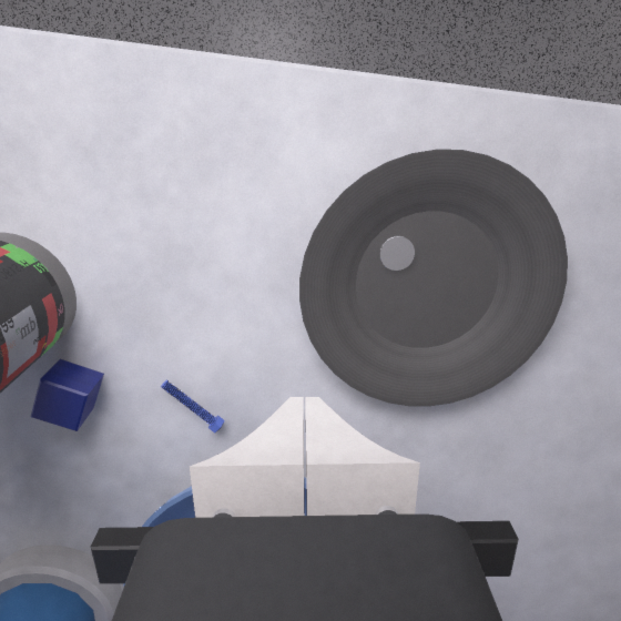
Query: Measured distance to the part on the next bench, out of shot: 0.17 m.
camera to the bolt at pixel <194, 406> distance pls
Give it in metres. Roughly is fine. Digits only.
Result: 0.29
